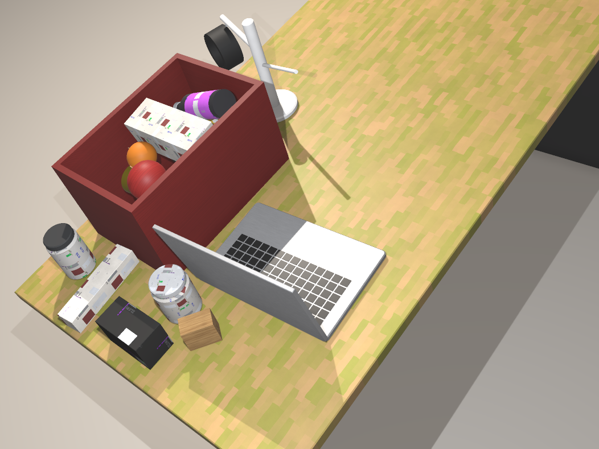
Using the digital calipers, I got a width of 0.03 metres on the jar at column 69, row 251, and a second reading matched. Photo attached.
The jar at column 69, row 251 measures 0.03 metres across.
